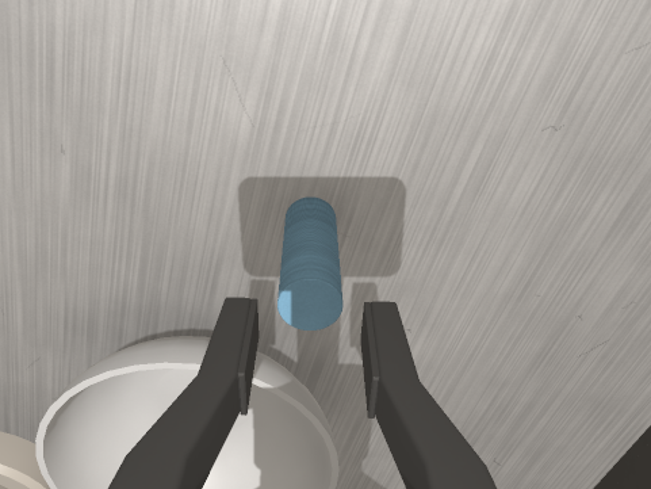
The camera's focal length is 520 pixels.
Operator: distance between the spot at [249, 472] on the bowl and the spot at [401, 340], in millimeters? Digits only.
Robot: 176
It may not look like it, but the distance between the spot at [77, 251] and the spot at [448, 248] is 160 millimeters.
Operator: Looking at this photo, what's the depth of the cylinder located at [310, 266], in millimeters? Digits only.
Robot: 166
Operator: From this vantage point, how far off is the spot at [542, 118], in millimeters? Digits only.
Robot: 194
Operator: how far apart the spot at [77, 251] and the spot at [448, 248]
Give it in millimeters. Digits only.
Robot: 160
